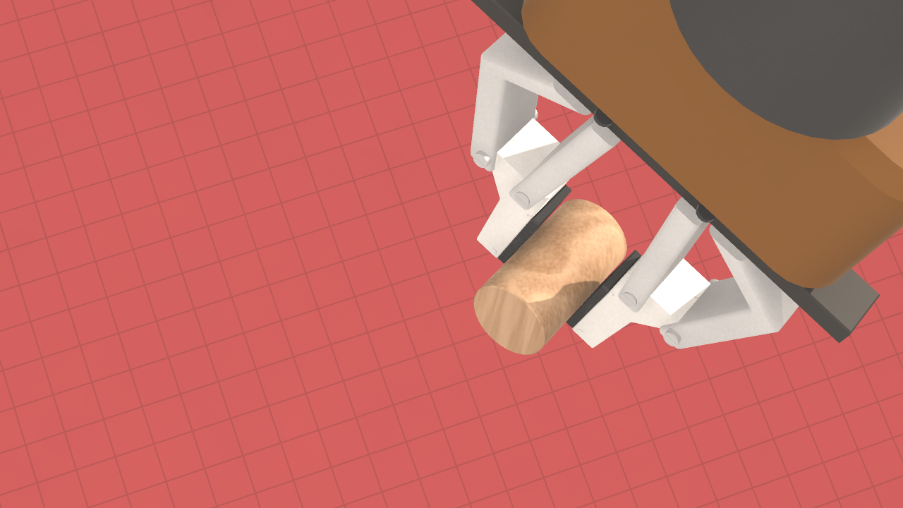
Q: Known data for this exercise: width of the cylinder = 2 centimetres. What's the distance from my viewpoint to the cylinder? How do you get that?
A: Physical span ~ 2.0 cm (given)
Edge pixels: (520, 247), (581, 304)
Span in pixels = sqrt((581 - 520)**2 + (304 - 247)**2) = 83 px
Focal length ~ 1850 px
Distance from the camera = focal length * physical span / span in pixels = 1850 * 2.0 / 83 = 44.6 cm
